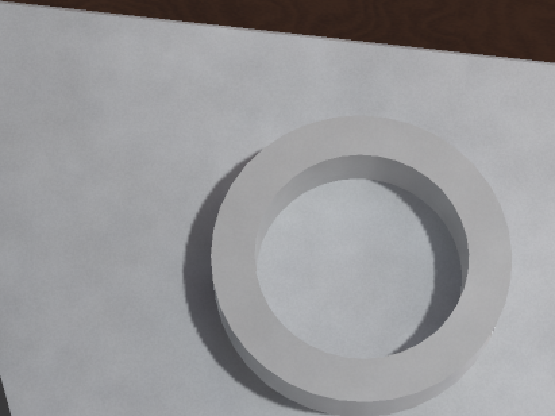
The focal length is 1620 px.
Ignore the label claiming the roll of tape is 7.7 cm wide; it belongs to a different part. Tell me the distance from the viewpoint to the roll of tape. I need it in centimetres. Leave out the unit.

58.8

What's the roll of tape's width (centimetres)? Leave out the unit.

10.6

